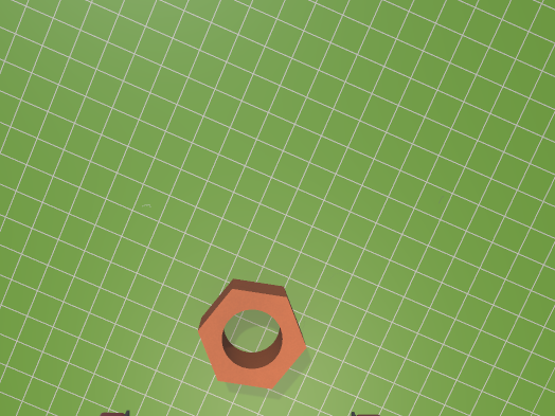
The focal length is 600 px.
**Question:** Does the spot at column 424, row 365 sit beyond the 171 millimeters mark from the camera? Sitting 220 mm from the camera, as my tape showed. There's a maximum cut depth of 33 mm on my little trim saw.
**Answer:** Yes.

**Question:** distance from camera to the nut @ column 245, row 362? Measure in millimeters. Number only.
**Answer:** 205

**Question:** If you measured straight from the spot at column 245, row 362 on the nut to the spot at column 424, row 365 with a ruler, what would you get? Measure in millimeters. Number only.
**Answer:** 66

